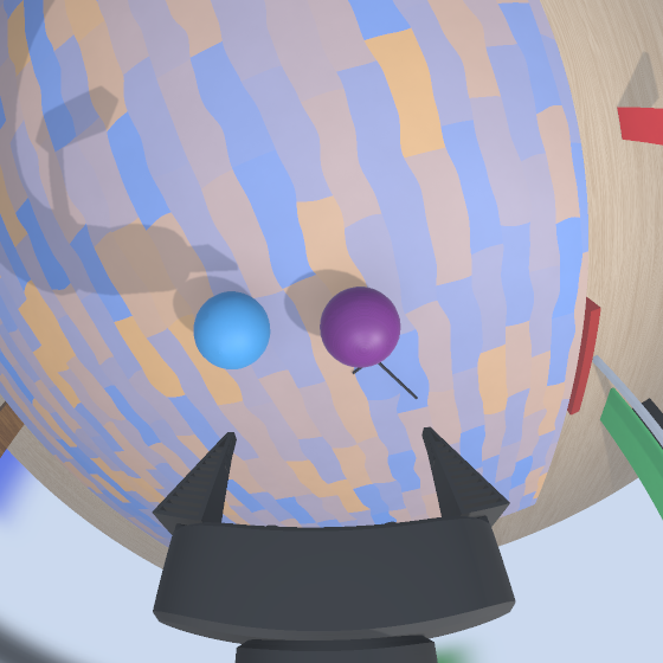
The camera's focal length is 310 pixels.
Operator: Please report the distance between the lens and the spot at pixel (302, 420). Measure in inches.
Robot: About 14.3 in.
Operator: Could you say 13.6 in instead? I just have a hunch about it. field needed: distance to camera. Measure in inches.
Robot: The camera is 14.3 in from the spot at pixel (302, 420).
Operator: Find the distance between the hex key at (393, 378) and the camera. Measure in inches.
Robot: 12.8 in.
